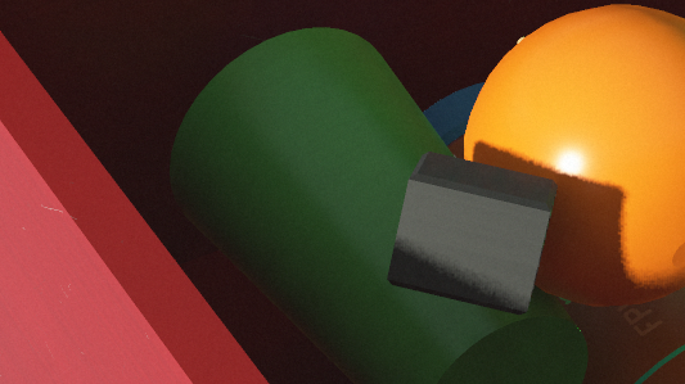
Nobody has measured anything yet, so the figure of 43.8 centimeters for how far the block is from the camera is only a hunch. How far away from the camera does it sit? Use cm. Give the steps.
Actual span ≈ 3.1 cm
Edges: (401, 215), (542, 249)
Span in pixels = sqrt((542 - 401)^2 + (249 - 215)^2) = 145 px
Focal length ≈ 2580 px
Depth = focal length * actual span / span in pixels = 2580 * 3.1 / 145 = 55.2 cm
